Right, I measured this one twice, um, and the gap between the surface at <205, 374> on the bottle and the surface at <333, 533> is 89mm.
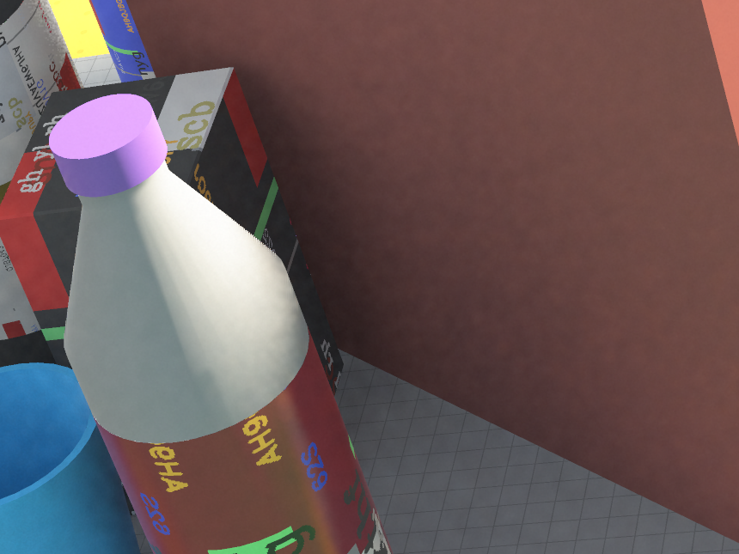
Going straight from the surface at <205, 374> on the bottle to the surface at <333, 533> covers 89mm.
